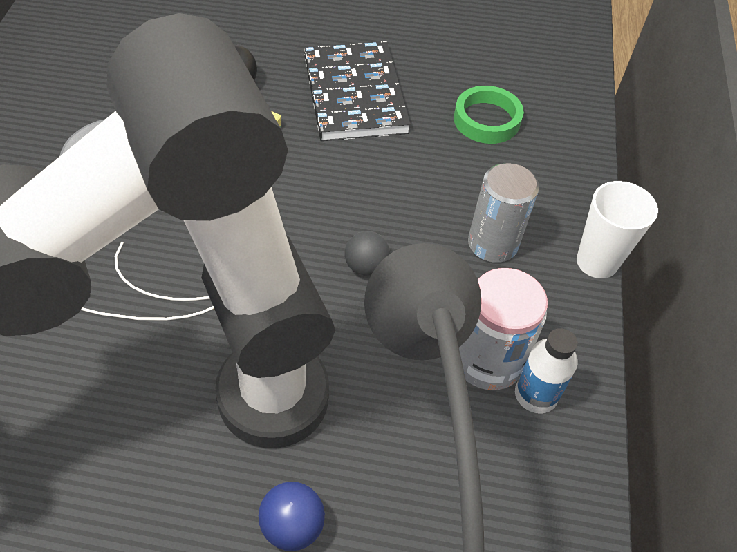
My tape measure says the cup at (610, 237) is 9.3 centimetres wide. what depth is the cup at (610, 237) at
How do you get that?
Physical span = 9.3 cm (as stated)
Opposite edges: (589, 212), (635, 246)
Span in the image = sqrt((635 - 589)^2 + (246 - 212)^2) = 57 px
Focal length: about 810 px
Distance from the camera = focal length * physical span / span in the image = 810 * 9.3 / 57 = 132.2 cm
